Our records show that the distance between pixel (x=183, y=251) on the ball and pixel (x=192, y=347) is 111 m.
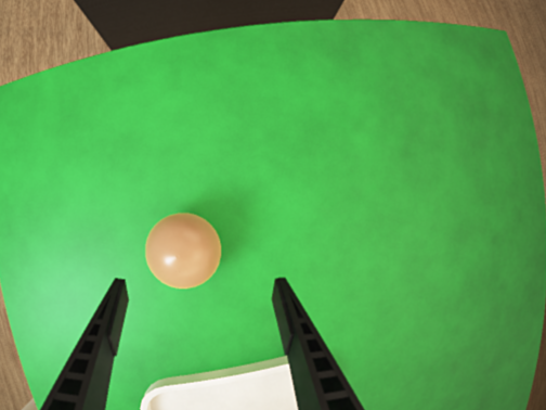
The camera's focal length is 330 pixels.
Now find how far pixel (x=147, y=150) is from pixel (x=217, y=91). about 78 mm
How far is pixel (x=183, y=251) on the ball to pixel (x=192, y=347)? It looks closer to 111 mm, so I'd double-check that 111 m.
